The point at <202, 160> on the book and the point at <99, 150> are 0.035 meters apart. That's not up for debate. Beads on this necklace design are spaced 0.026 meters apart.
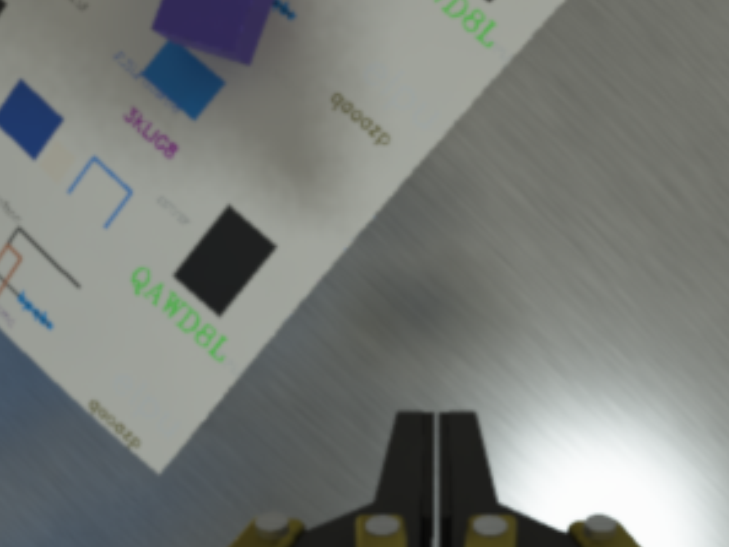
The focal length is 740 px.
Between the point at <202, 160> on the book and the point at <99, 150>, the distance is 0.035 meters.
